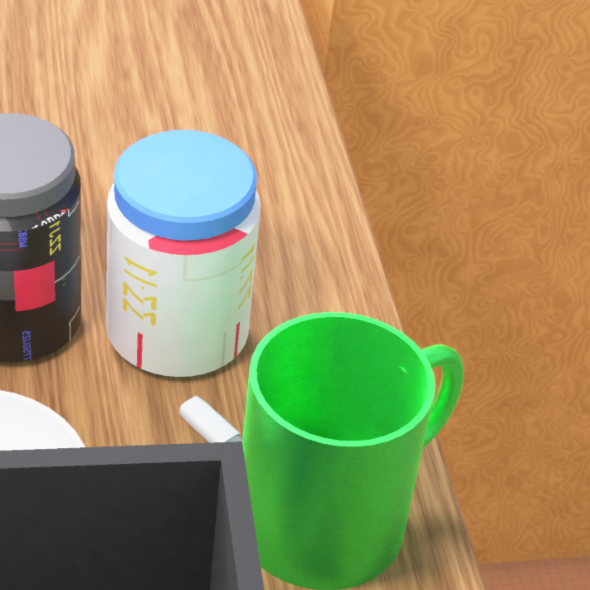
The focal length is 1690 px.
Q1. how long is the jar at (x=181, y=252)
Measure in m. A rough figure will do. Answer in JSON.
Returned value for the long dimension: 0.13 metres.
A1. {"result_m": 0.13}

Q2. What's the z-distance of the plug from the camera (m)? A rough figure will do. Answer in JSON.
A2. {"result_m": 0.88}

